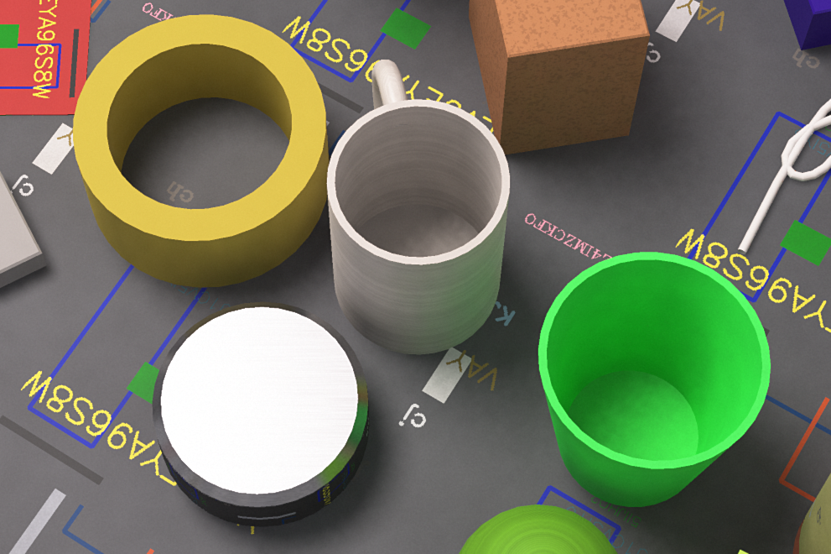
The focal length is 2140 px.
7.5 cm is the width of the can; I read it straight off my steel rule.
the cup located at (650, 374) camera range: 77.4 cm.
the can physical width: 7.5 cm.
